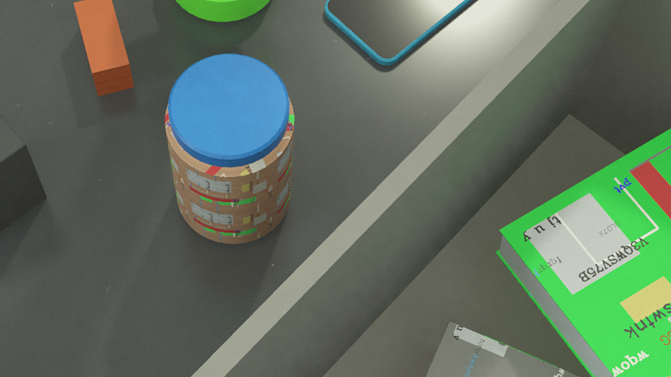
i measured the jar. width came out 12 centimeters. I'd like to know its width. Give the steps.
Real size ≈ 12.0 cm (as stated)
No estimate is needed, so the answer is 12.0 cm.
